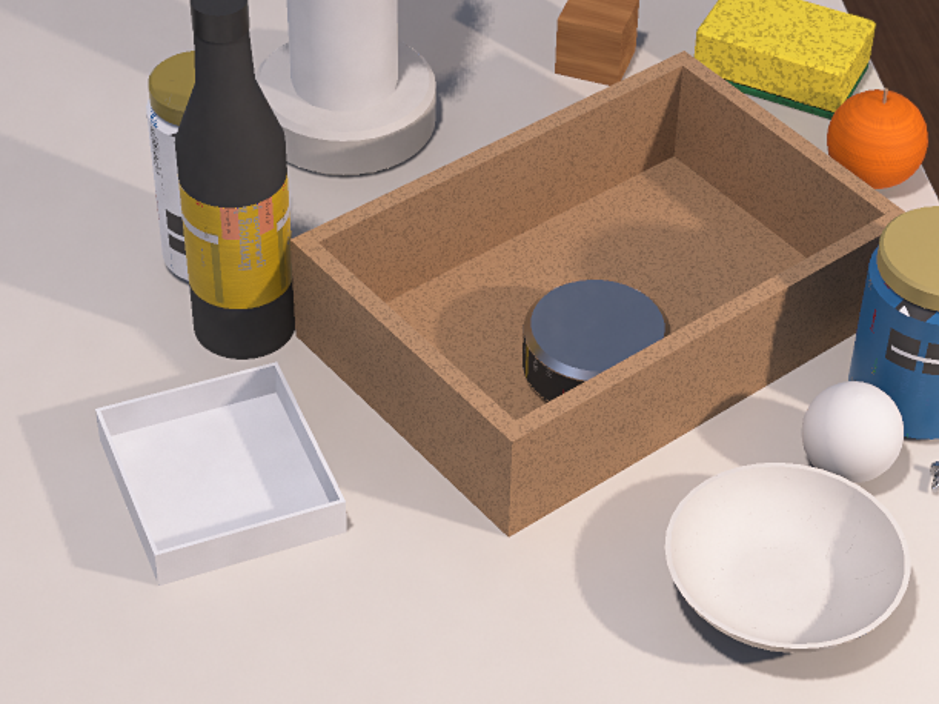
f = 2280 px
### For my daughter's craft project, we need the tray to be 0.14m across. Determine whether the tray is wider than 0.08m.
yes

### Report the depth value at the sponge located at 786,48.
about 1.5m

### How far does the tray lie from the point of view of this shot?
about 1.26m

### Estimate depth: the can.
about 1.3m

